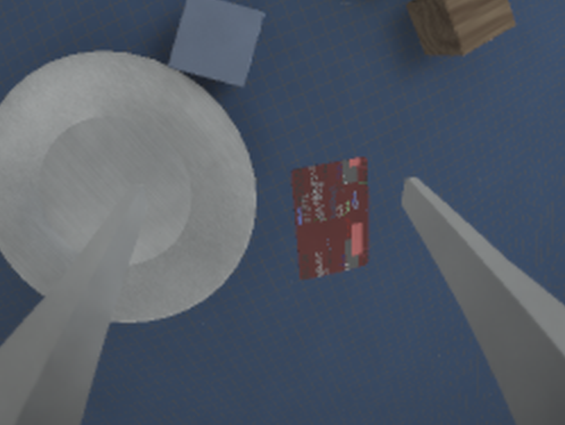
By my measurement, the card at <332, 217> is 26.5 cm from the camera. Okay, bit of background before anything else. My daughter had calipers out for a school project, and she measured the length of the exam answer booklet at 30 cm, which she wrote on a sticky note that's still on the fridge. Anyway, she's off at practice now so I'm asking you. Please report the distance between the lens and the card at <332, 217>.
26.5 cm

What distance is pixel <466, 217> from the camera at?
Around 29.9 cm

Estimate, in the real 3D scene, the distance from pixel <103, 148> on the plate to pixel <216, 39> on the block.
Around 9.9 cm

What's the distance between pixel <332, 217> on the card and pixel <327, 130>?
Around 6.1 cm

